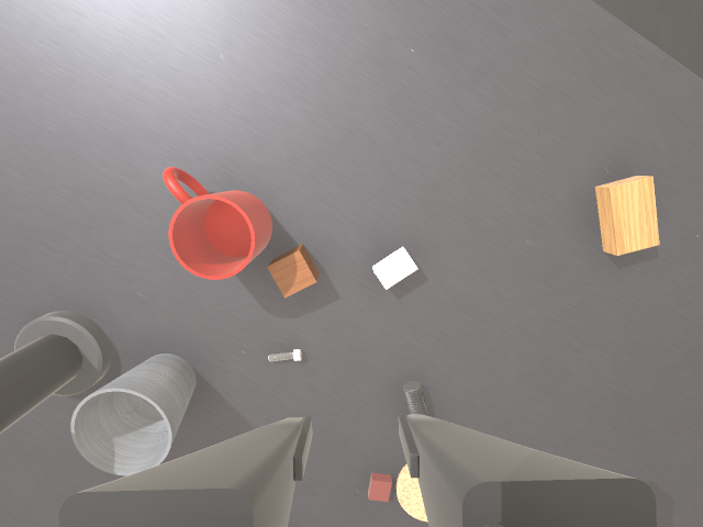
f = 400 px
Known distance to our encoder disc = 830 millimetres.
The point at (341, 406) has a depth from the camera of 449 millimetres.
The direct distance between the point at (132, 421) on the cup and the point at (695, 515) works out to 670 millimetres.
